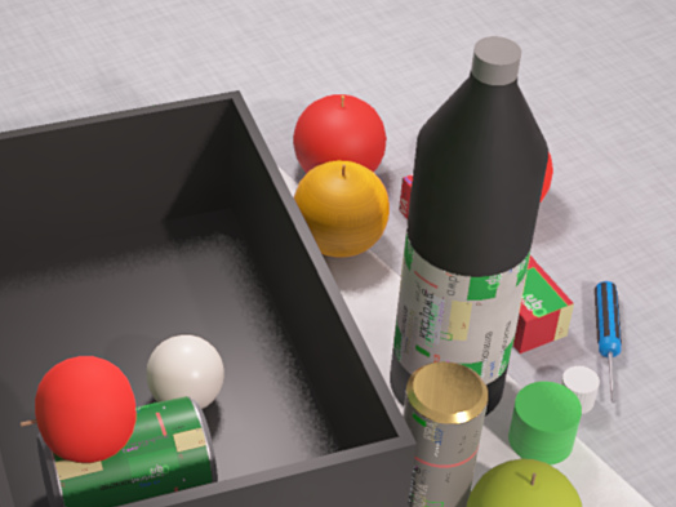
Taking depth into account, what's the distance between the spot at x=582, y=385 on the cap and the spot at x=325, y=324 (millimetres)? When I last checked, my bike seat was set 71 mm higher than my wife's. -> 206 mm
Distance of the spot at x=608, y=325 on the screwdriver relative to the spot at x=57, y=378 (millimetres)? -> 454 mm
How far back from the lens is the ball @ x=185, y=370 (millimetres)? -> 1110 mm
